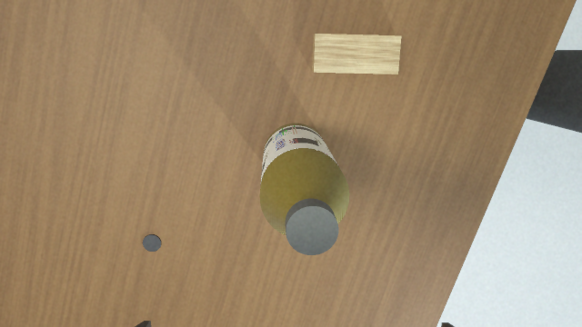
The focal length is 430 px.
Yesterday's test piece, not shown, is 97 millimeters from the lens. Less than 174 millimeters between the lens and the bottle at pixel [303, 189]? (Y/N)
N.
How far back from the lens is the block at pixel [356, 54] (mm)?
394 millimeters.
